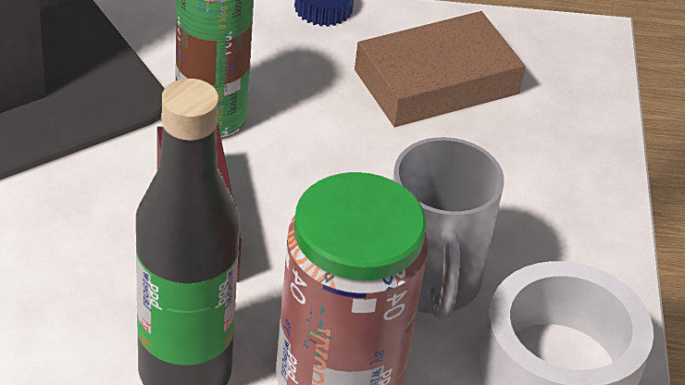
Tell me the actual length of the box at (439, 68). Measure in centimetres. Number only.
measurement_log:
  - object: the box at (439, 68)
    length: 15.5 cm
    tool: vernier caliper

15.5

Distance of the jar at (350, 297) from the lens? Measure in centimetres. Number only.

124.8

